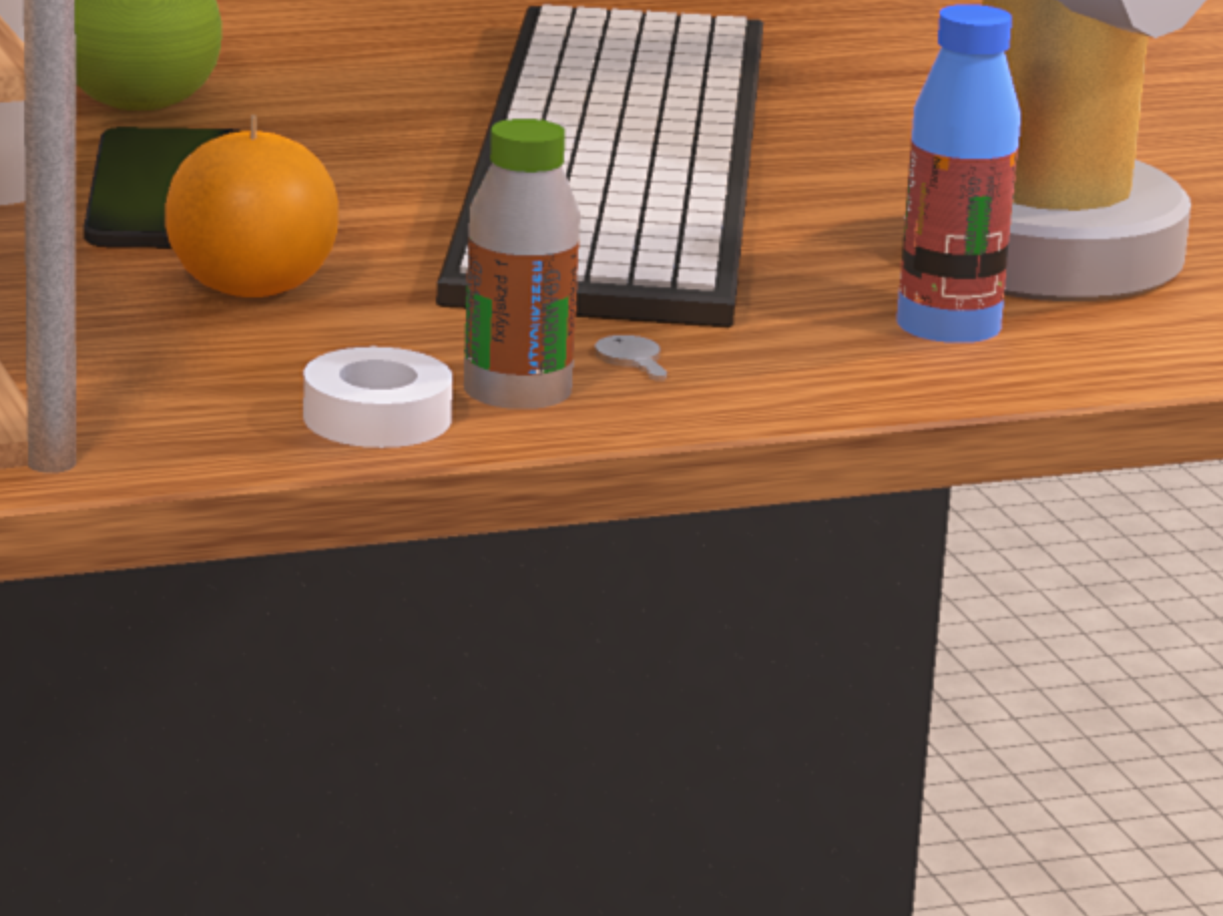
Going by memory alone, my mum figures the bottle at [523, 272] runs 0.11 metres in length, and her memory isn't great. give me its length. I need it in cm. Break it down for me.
Depth ≈ 143.3 cm
Opposite edges: (516, 408), (529, 119)
Size in pixels = √((529 − 516)² + (408 − 119)²) = 289 px
Focal length ≈ 3530 px
Physical size = depth × size in pixels ÷ focal length = 143.3 × 289 ÷ 3530 = 11.7 cm
